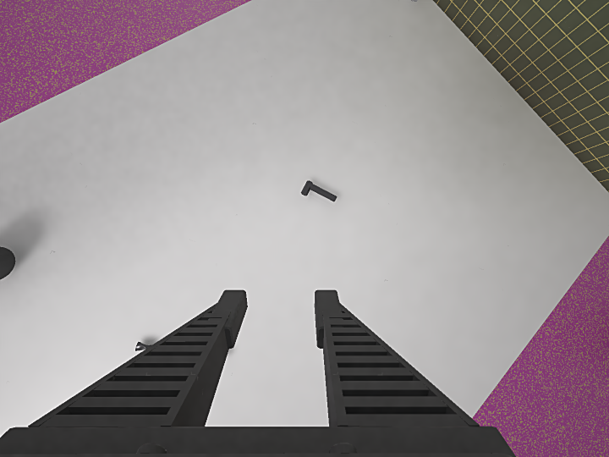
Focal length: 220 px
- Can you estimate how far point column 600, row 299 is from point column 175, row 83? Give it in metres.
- 2.207 m
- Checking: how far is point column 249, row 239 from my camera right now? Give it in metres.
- 0.288 m
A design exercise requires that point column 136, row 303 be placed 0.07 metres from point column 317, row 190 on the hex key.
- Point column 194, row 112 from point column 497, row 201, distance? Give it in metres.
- 0.474 m
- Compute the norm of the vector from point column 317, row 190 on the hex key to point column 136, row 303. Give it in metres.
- 0.258 m
